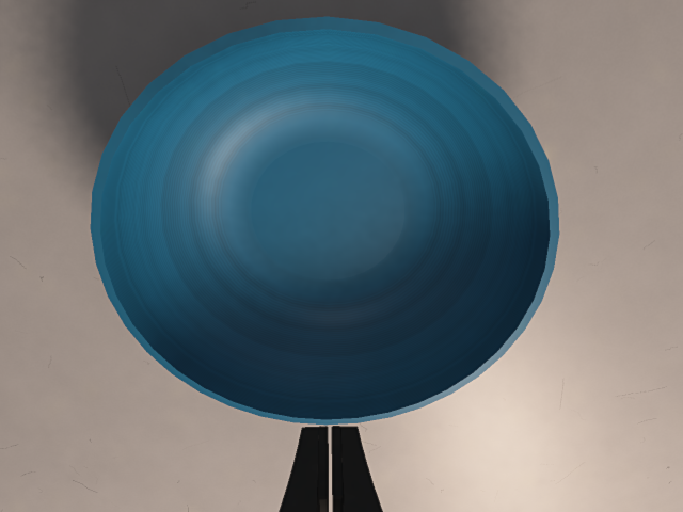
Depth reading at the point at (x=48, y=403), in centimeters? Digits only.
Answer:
26.4
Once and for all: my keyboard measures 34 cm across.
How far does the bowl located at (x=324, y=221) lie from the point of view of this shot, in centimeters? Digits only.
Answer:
20.8
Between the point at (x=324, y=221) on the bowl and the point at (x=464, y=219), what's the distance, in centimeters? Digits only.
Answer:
5.4
